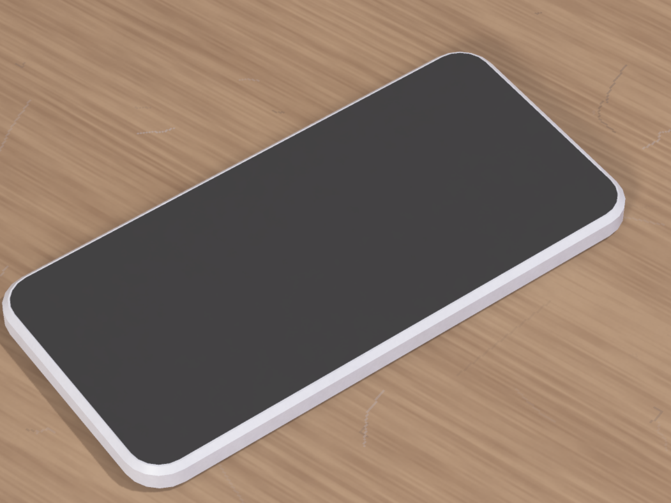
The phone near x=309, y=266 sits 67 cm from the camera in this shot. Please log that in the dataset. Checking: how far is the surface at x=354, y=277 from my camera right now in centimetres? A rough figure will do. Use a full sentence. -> The range from the camera to the surface at x=354, y=277 is 67 cm.
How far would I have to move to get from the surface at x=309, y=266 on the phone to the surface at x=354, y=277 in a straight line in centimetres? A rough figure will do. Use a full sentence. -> From the surface at x=309, y=266 on the phone to the surface at x=354, y=277 it is 1 cm.
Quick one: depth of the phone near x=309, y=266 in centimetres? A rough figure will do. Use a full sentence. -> The camera is separated from the phone near x=309, y=266 by 67 cm.
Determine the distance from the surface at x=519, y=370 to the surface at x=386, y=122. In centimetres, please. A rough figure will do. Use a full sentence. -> In the real scene, the surface at x=519, y=370 and the surface at x=386, y=122 are separated by 8 cm, point to point.
